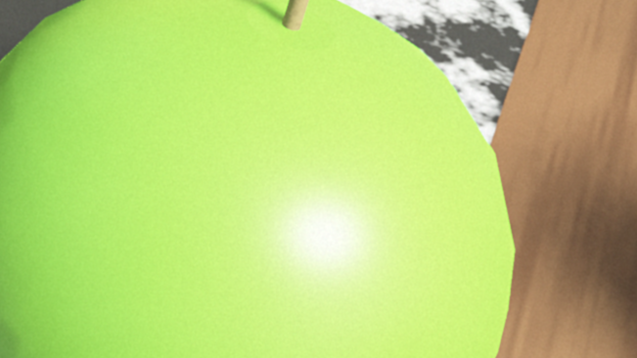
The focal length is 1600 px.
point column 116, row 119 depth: 19.1 centimeters
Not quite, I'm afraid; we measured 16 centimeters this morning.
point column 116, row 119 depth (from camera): 16 centimeters
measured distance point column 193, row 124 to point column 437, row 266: 2.9 centimeters
